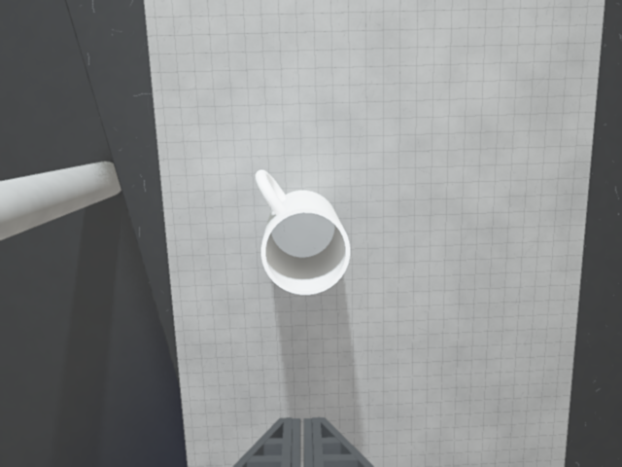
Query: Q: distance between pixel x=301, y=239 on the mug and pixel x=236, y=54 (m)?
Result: 0.189 m
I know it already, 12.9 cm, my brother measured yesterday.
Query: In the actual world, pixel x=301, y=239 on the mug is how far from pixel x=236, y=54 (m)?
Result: 0.129 m
